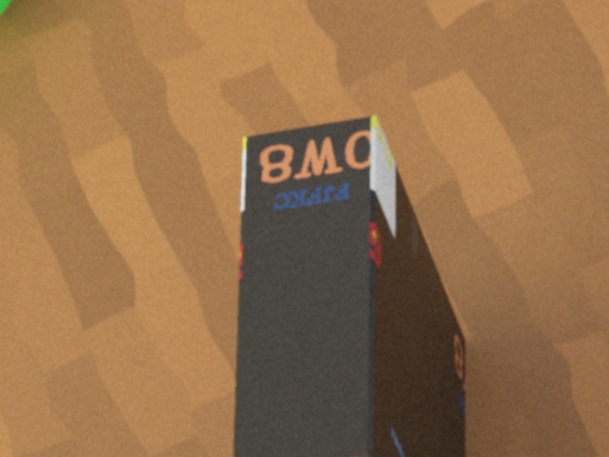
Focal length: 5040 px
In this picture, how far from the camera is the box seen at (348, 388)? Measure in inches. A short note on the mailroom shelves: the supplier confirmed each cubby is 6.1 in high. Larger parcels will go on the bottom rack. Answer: 38.7
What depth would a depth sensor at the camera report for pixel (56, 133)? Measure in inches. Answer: 45.5
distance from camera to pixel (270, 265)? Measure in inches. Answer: 39.7
